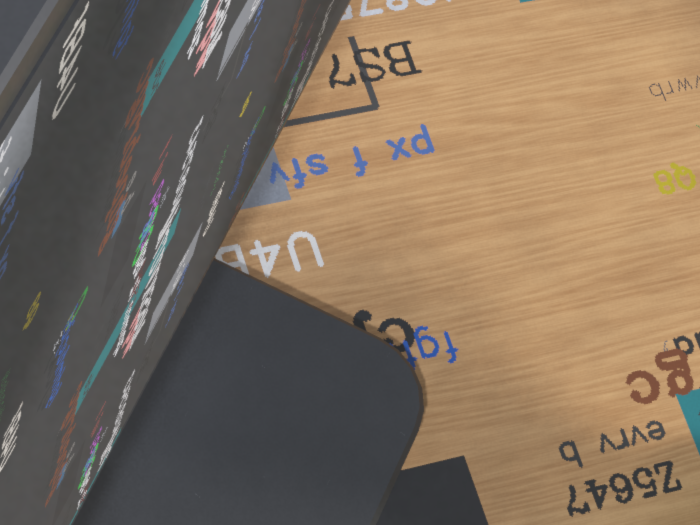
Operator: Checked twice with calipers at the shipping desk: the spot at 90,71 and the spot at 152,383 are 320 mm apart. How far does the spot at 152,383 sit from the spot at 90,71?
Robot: 320 mm.
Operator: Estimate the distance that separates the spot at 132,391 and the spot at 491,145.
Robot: 183 mm.
